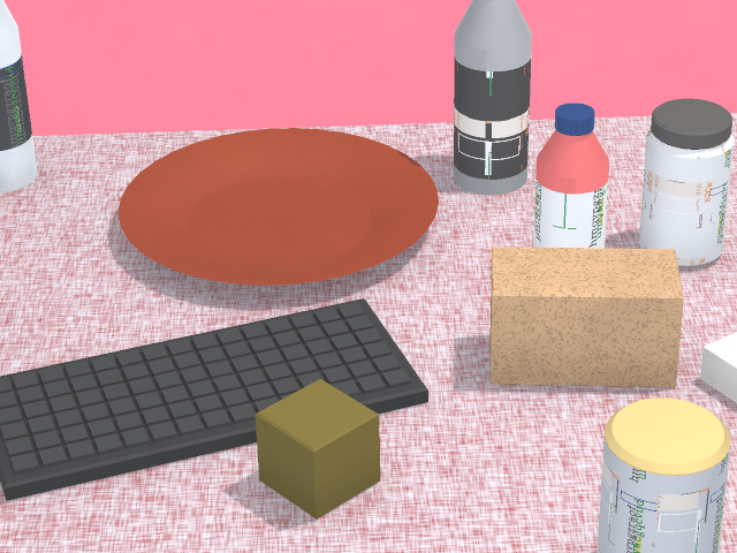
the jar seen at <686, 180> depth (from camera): 137.6 centimetres
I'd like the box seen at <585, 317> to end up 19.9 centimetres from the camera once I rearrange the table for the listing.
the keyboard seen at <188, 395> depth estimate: 126.4 centimetres
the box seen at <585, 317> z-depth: 125.8 centimetres
